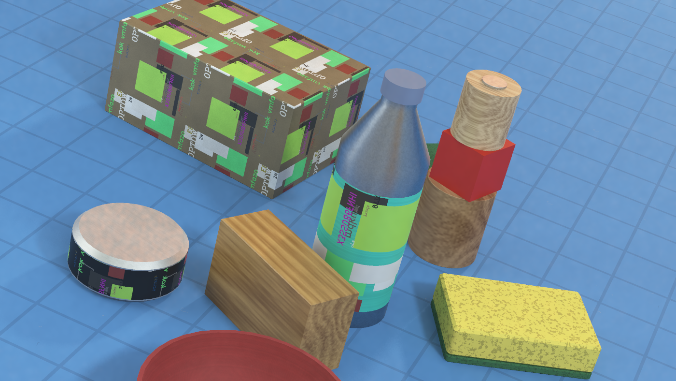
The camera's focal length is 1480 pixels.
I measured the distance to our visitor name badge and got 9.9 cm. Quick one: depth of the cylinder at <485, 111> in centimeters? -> 113.5
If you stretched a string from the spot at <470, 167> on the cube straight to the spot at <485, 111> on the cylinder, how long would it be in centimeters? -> 4.8
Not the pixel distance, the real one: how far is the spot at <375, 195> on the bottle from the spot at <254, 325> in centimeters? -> 12.6
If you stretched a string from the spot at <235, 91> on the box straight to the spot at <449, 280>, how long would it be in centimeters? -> 24.1
